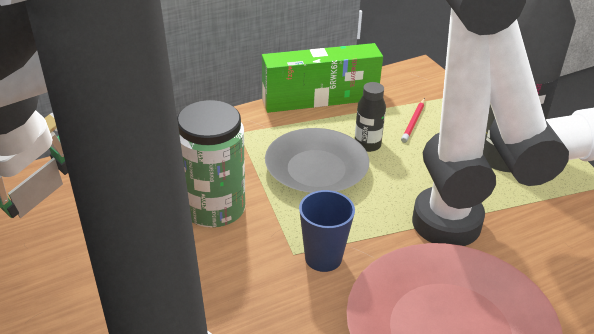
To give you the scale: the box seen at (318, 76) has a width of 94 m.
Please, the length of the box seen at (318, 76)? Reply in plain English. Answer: My estimate is 194mm.
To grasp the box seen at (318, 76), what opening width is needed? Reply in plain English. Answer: I think there's been a mix-up: it looks like 94mm, not 94 m.
